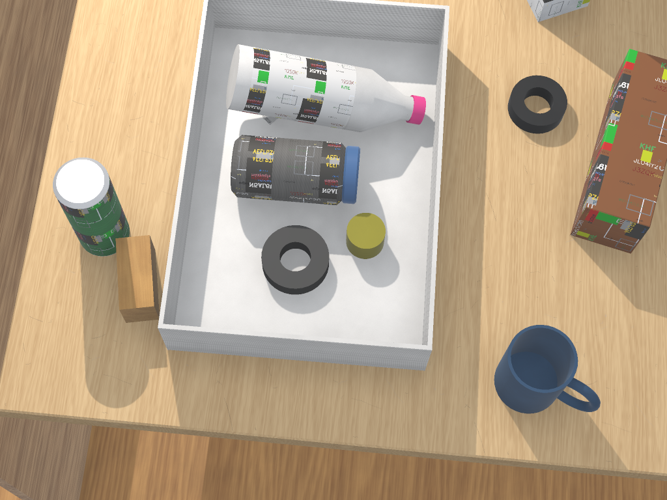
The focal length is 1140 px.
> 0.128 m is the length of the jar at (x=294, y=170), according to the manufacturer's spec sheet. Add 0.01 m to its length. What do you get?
0.138 m
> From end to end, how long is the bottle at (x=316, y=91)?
0.211 m
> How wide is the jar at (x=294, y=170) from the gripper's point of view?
0.064 m
